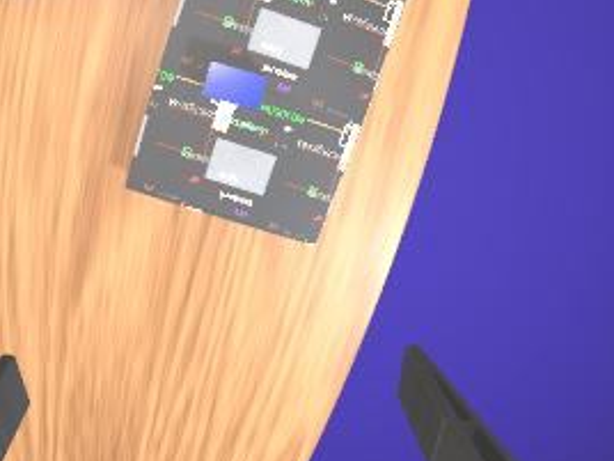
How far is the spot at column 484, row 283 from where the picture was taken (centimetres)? 119.7 cm
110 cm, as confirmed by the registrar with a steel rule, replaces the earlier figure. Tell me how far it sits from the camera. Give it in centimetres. 110 cm
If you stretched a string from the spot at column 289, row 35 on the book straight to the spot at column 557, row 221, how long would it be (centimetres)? 103.1 cm
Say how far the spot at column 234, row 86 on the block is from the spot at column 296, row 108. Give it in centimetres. 4.3 cm
